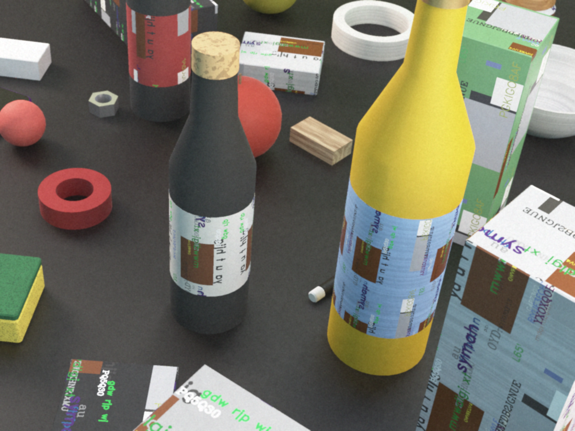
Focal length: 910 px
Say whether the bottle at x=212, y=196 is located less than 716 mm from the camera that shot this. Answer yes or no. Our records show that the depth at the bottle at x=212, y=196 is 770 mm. No.
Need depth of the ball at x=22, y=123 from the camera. Approx. 1051 mm.
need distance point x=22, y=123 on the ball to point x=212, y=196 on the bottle Approx. 381 mm.
